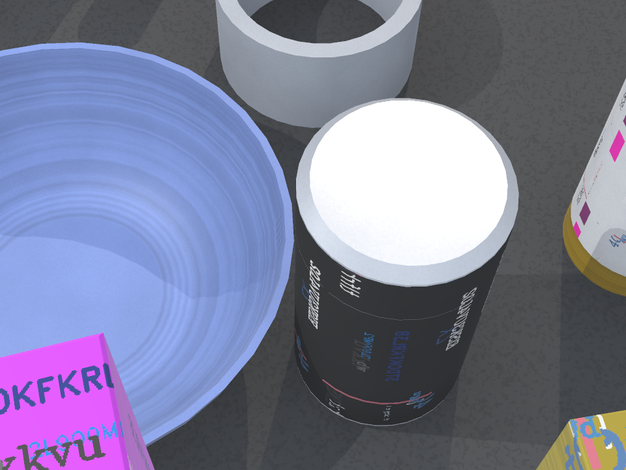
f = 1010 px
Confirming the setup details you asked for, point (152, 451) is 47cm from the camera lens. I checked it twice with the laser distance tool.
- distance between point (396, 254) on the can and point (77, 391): 16.7cm
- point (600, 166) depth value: 46.9cm
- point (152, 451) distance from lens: 47cm
